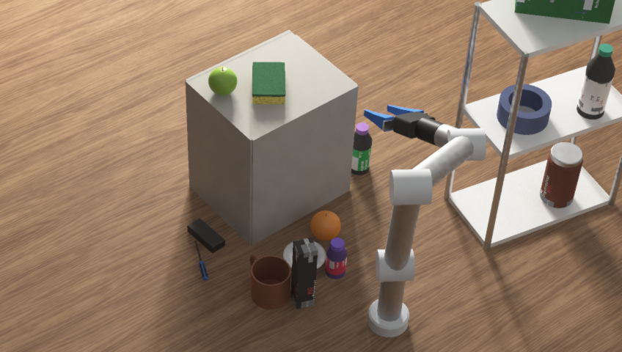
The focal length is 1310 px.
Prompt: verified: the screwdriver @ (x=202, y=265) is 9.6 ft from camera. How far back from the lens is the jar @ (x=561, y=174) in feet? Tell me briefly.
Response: The camera is 9.9 ft from the jar @ (x=561, y=174).

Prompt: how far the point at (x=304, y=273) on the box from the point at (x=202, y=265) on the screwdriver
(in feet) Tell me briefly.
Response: I get 0.9 ft.

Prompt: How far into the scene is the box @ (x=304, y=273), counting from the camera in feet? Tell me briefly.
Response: 9.1 ft.

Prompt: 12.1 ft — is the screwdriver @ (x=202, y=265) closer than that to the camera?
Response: yes

